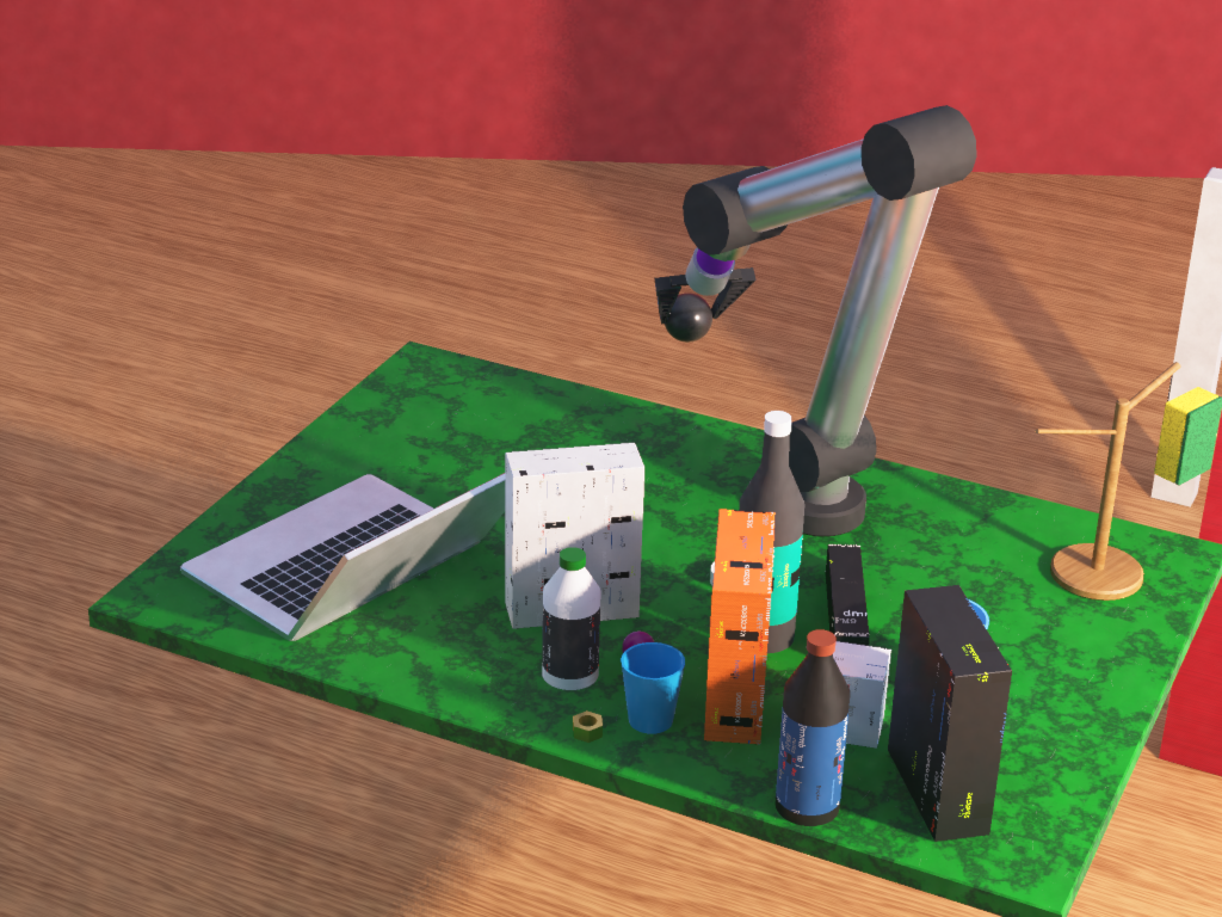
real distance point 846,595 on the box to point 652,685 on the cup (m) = 0.33
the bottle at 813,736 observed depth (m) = 2.44
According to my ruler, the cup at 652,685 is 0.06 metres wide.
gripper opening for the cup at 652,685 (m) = 0.06
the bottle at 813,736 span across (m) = 0.07
